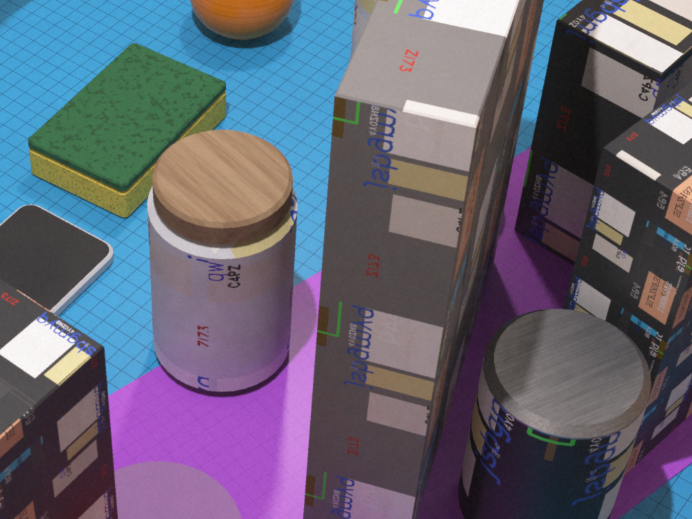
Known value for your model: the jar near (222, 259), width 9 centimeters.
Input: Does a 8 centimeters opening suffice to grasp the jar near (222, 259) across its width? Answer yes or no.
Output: no
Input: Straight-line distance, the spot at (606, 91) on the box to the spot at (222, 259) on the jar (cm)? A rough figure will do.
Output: 28 centimeters
